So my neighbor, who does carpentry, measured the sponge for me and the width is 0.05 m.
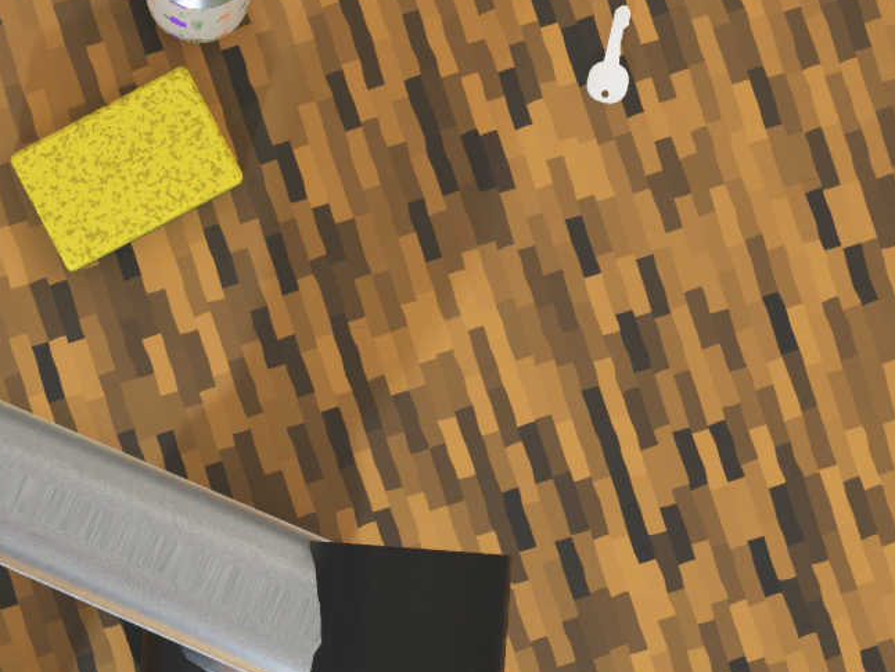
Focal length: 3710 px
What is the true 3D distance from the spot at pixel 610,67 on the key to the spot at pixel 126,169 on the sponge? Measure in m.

0.19

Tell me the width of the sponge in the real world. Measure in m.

0.05

